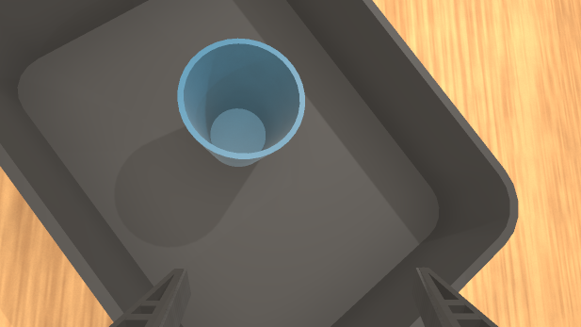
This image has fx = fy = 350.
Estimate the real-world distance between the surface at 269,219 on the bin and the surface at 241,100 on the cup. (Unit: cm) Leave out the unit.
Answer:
8.8
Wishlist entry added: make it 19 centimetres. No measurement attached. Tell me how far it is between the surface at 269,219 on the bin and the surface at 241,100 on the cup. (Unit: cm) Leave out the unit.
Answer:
8.8
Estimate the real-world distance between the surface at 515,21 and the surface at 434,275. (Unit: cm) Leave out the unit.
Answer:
30.2
